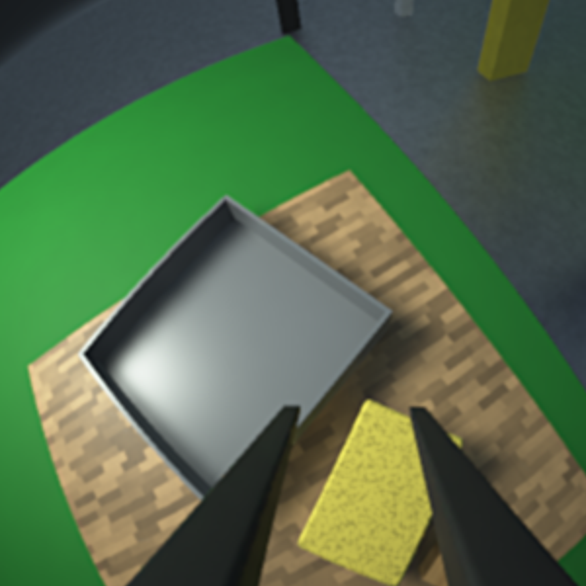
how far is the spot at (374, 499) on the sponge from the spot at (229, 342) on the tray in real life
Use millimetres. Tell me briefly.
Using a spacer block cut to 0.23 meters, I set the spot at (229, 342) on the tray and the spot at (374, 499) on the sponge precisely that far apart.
It comes to 230 millimeters.
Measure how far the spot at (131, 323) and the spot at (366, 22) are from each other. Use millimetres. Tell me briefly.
It comes to 3358 millimeters.
